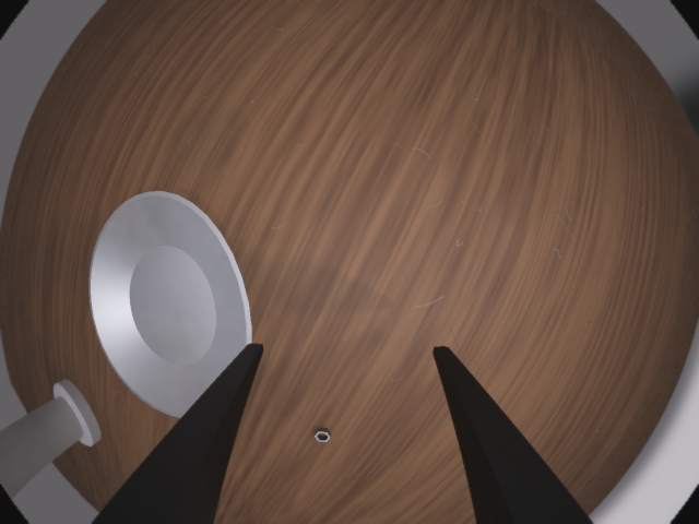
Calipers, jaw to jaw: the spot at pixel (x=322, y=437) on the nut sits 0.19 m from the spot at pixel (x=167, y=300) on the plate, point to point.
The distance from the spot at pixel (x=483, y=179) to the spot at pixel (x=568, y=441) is 0.373 m.
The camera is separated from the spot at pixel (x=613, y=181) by 0.188 m.
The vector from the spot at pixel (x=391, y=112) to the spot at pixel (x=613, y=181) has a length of 0.295 m.
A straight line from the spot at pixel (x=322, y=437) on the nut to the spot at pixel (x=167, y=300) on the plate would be 0.19 m long.
